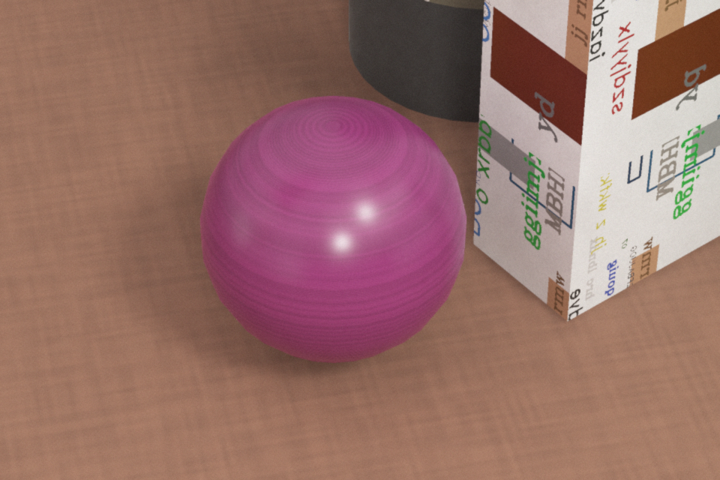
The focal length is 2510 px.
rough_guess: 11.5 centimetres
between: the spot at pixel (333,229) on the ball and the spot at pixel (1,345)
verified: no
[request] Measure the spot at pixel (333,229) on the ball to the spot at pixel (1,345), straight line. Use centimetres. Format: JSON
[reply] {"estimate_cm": 10.4}
